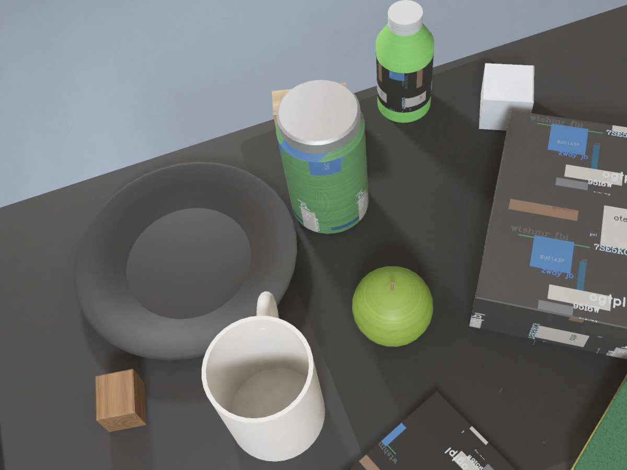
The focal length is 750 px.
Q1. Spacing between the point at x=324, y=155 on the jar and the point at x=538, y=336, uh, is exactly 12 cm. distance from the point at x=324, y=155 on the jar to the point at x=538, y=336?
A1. 12 cm

